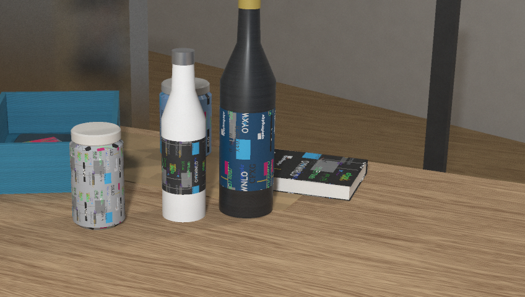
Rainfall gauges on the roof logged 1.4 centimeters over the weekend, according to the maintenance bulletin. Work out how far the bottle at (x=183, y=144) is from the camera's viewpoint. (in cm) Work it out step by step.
Actual span: about 5.8 cm
Edges: (161, 134), (205, 134)
Apparent span = 205 - 161 = 44 px
Focal length: about 920 px
Depth = focal length * actual span / apparent span = 920 * 5.8 / 44 = 121.3 cm
